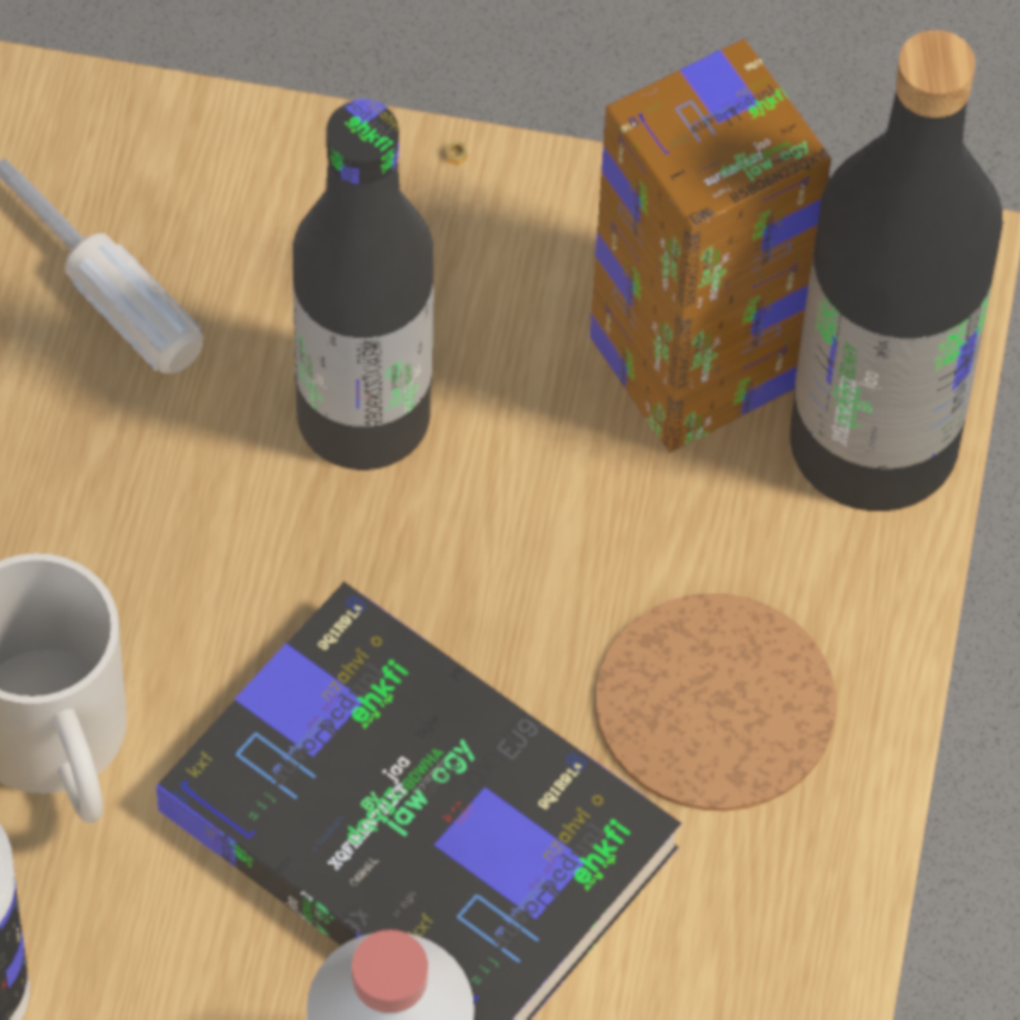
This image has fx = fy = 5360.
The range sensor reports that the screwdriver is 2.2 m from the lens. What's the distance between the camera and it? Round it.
2.2 m
